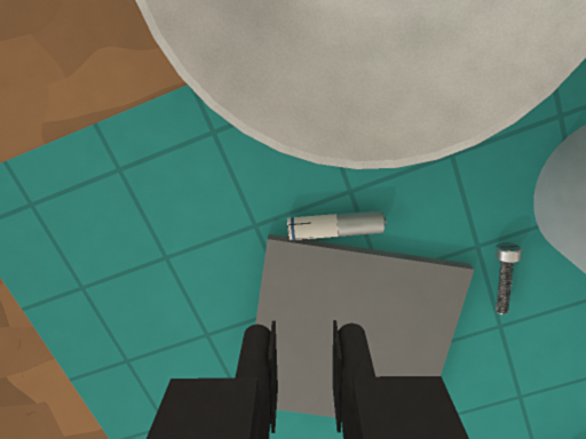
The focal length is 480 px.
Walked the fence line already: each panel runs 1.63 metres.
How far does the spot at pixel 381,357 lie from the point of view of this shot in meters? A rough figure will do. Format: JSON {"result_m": 0.25}
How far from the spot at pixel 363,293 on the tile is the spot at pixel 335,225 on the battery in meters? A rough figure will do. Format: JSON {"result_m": 0.04}
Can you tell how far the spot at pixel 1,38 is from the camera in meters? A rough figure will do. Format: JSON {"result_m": 0.2}
